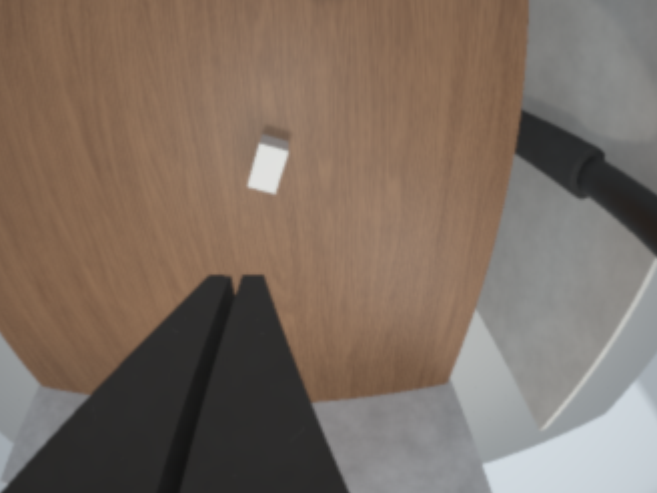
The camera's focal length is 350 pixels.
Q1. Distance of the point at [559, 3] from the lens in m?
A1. 0.412 m.

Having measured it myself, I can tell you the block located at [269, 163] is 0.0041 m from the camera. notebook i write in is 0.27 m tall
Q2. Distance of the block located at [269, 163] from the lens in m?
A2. About 0.364 m, going by the photo. Is 0.0041 m a typo?

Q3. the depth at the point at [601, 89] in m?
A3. 0.389 m.

